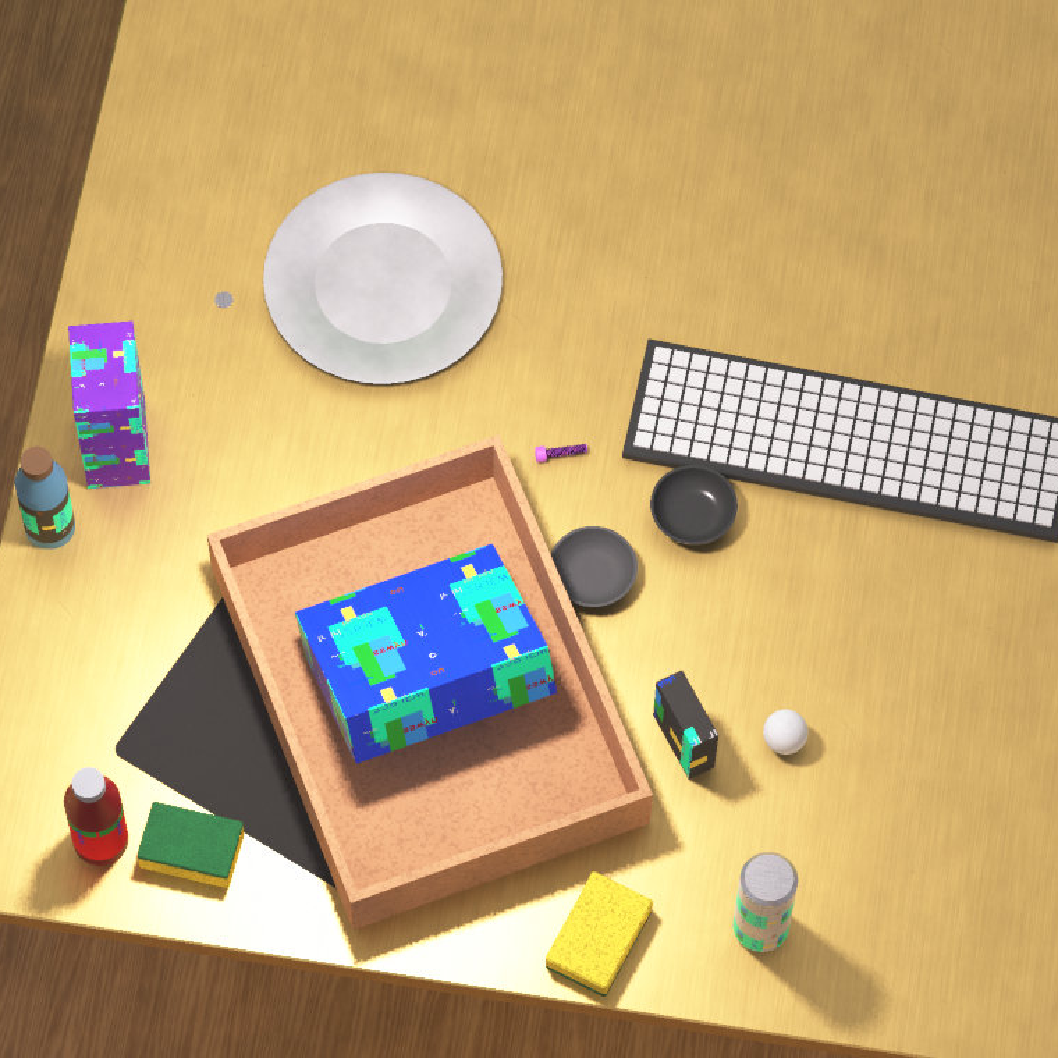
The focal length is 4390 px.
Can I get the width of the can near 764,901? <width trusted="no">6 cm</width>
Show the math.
Depth: about 399.9 cm
Opposite edges: (736, 897), (792, 906)
Size in pixels = sqrt((792 - 736)^2 + (906 - 897)^2) = 57 px
Physical size = depth * size in pixels / focal length = 399.9 * 57 / 4390 = 5.2 cm
